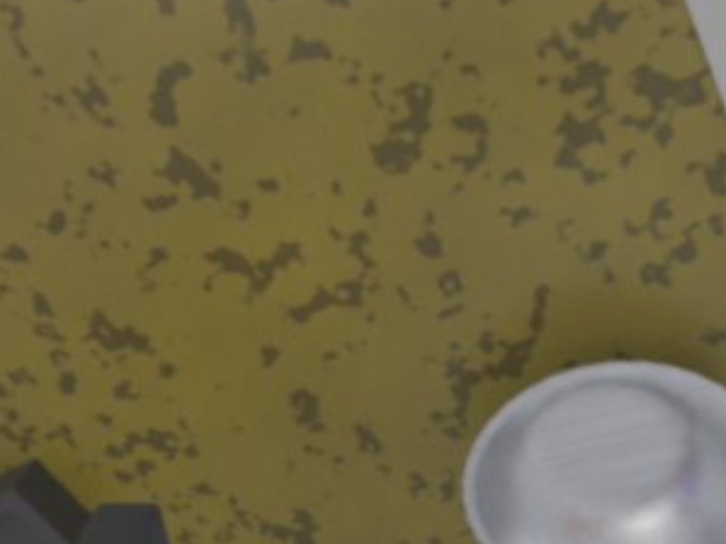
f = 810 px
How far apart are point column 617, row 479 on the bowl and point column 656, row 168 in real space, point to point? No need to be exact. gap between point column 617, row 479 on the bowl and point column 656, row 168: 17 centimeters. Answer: 17 centimeters
